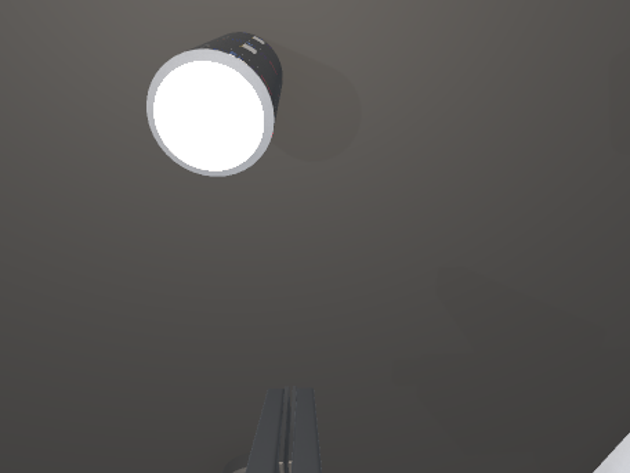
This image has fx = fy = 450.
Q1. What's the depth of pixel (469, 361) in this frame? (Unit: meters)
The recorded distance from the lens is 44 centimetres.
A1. 0.44 metres

